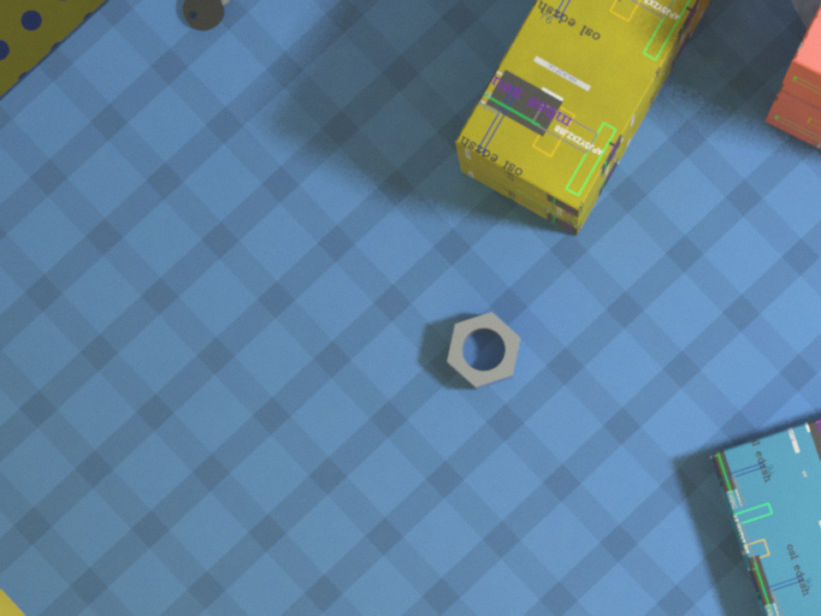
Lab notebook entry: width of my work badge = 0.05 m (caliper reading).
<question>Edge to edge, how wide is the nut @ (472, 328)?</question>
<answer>0.03 m.</answer>
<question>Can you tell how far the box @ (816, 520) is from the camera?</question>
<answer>1.47 m.</answer>
